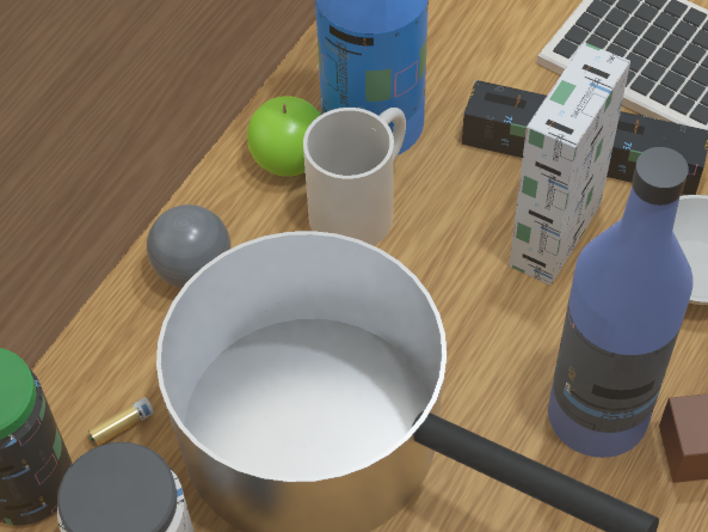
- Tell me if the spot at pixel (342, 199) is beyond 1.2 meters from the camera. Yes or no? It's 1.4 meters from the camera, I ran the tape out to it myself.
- Yes
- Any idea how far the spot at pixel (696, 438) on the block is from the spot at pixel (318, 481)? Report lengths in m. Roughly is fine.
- About 0.35 meters
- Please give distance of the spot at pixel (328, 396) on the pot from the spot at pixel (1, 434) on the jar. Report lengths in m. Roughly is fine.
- About 0.33 meters
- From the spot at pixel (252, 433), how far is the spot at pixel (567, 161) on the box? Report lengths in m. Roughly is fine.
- About 0.38 meters
